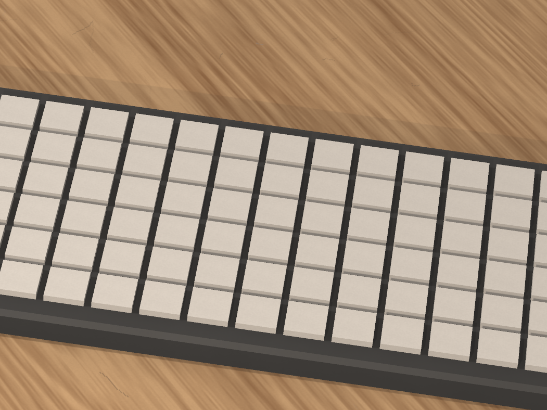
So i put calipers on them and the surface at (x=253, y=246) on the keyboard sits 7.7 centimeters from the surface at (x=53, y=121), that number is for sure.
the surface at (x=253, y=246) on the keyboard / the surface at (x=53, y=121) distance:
7.7 centimeters
